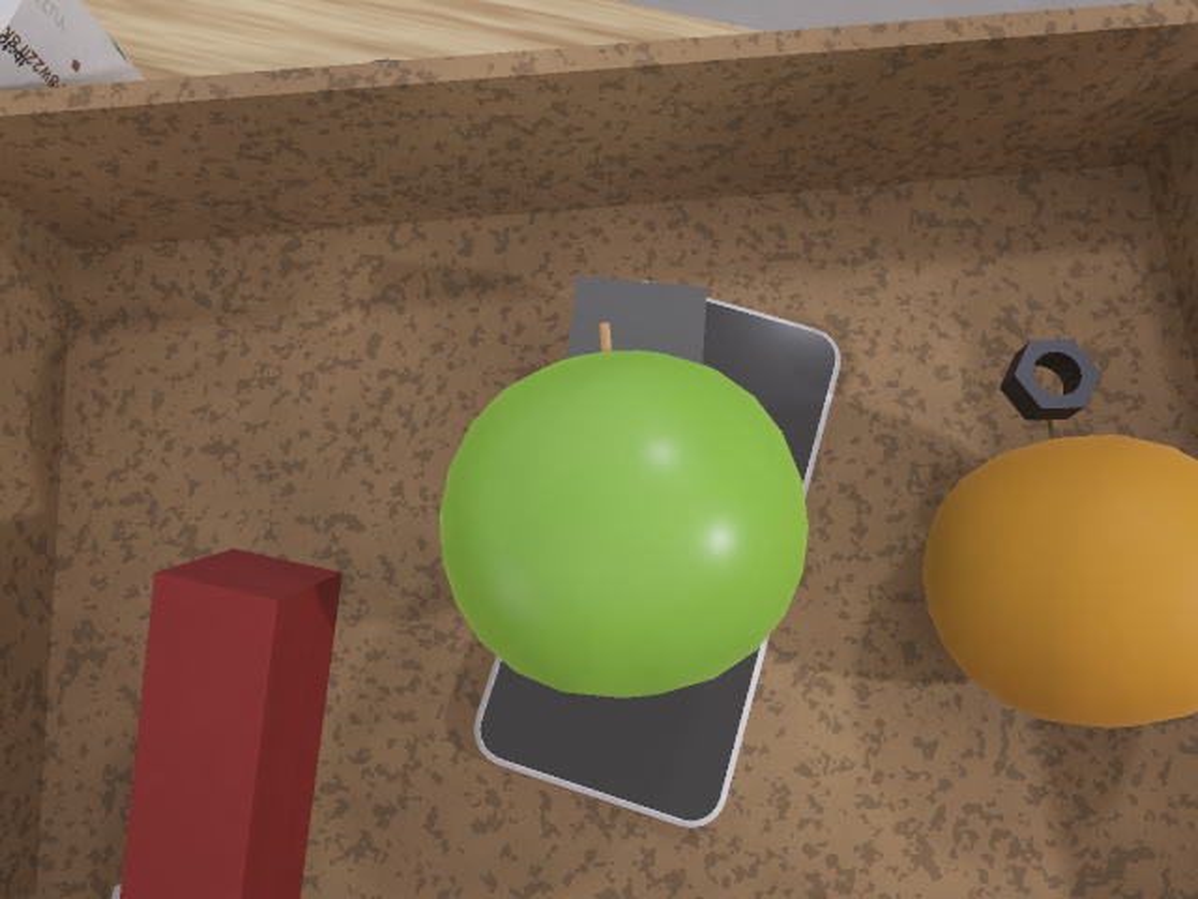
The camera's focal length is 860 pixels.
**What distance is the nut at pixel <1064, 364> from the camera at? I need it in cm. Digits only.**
23.1

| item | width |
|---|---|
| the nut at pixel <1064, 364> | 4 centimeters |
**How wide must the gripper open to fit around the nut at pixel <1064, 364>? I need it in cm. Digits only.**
4

